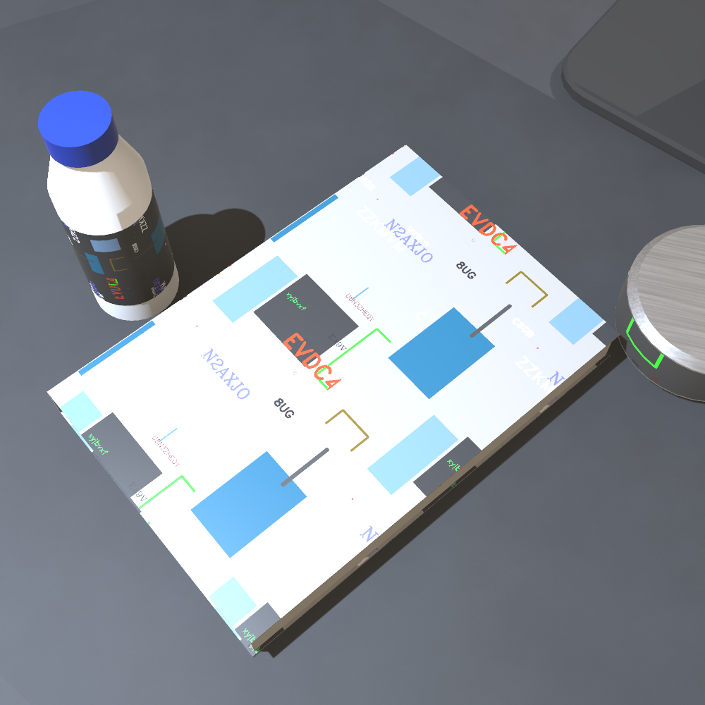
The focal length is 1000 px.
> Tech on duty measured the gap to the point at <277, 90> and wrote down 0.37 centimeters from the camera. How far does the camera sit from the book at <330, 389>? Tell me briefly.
Roughly 46.8 centimeters.
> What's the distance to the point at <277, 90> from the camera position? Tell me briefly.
Roughly 58.4 centimeters. The 0.37 centimeters figure must have the wrong number or unit.
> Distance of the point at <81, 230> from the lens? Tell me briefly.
The point at <81, 230> sits about 44.4 centimeters away.
